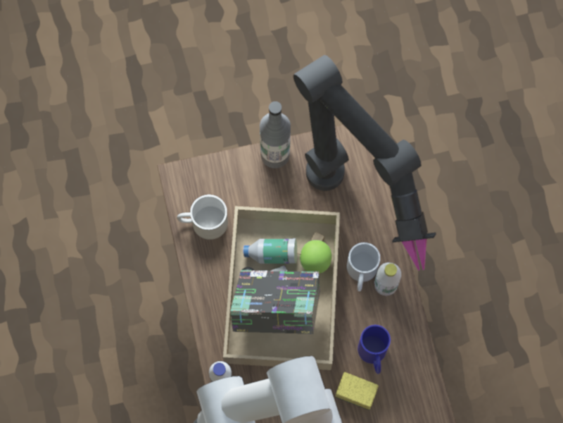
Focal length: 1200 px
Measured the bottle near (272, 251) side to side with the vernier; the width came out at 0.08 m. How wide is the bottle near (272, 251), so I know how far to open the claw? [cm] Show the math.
True size ≈ 8.0 cm (given)
There's nothing to calculate: the width is 8.0 cm.
